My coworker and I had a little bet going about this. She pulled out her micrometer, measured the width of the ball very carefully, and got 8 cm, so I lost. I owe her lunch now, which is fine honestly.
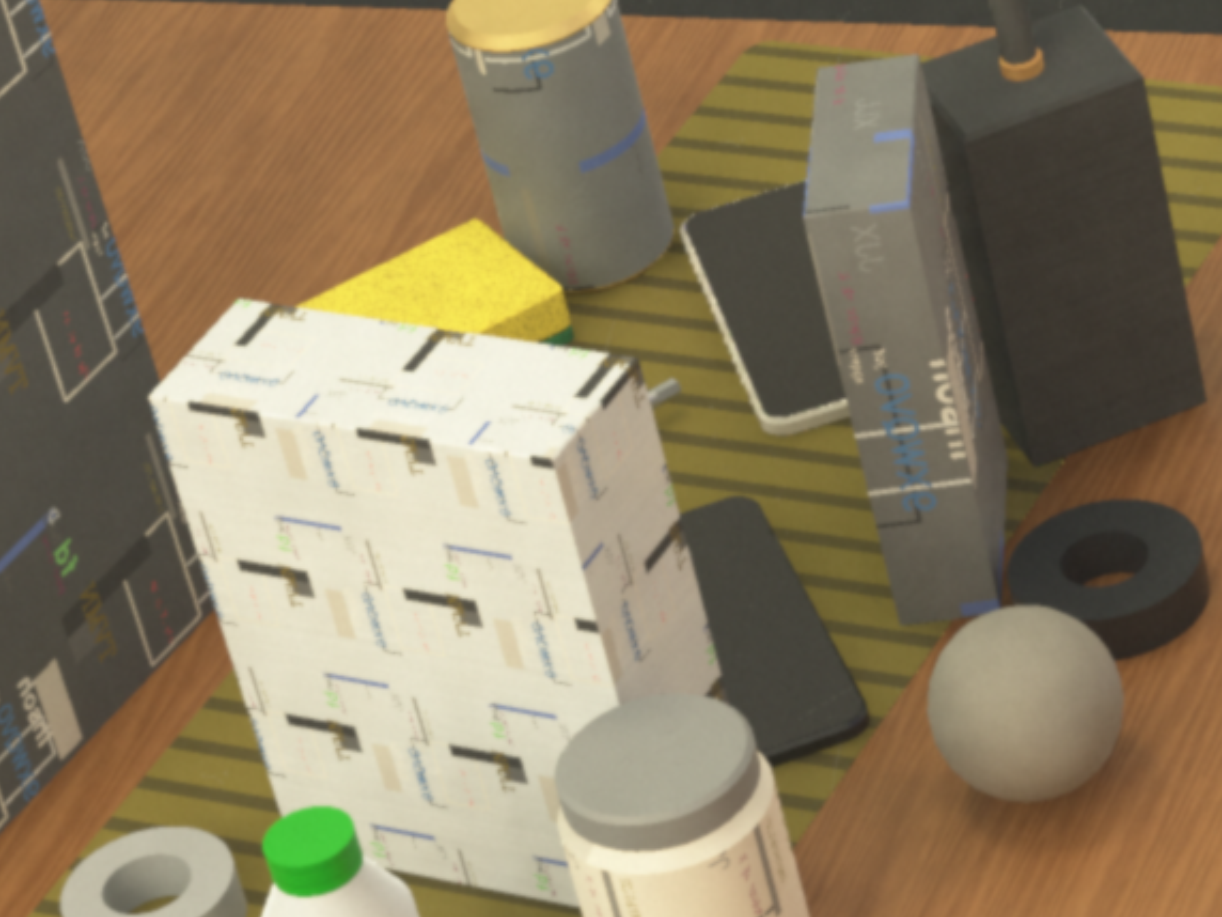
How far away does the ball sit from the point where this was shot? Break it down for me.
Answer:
Real size = 8.0 cm (given)
Edges: (928, 703), (1122, 703)
Size in the image = 1122 - 928 = 194 px
Focal length ≈ 5970 px
Depth = focal length · real size / size in the image = 5970 · 8.0 / 194 = 246.2 cm
